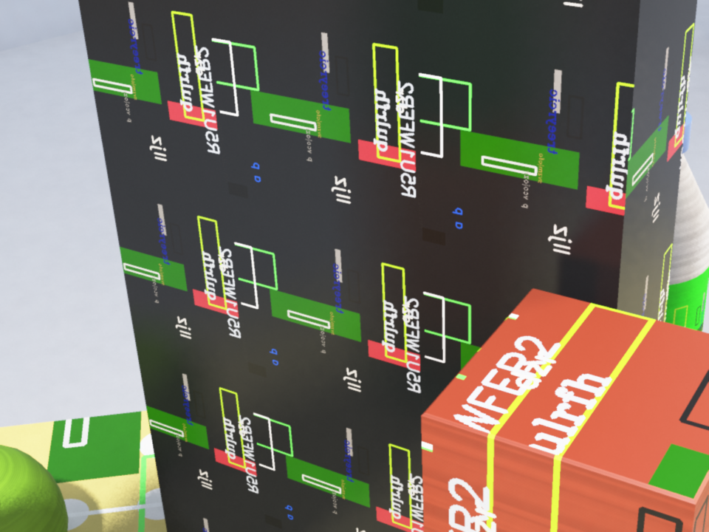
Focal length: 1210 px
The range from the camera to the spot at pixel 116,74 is 424 mm.
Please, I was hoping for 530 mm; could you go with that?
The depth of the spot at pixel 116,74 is 424 mm.
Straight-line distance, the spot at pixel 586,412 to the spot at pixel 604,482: 24 mm.
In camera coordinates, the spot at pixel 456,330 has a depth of 398 mm.
